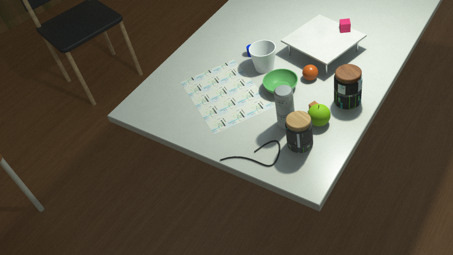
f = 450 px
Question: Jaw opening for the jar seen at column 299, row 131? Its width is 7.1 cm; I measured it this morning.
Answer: 7.1 cm

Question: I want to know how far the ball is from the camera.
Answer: 142.2 cm

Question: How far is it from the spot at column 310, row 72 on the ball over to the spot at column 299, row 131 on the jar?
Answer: 30.4 cm

